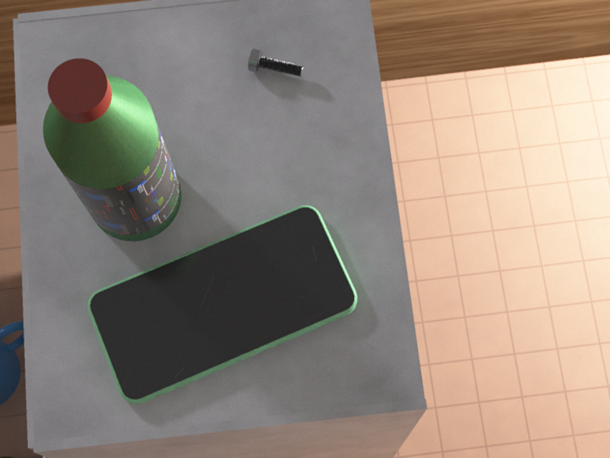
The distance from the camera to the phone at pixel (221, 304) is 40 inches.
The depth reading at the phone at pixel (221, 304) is 40 inches.
